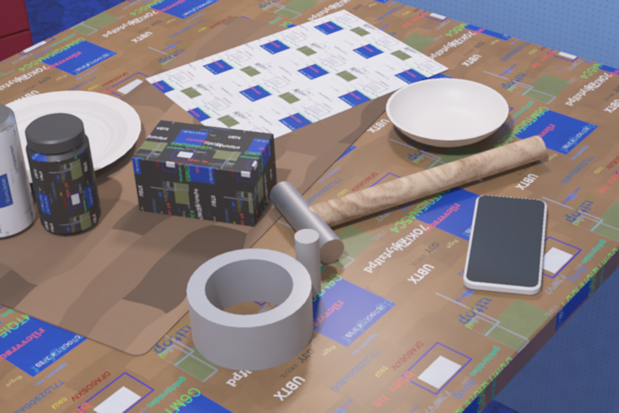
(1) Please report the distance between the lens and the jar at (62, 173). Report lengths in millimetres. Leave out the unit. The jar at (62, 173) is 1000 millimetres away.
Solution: 1000
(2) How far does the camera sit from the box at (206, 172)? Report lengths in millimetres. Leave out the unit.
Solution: 1021
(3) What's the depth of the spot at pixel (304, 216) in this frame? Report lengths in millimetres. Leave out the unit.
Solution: 1012
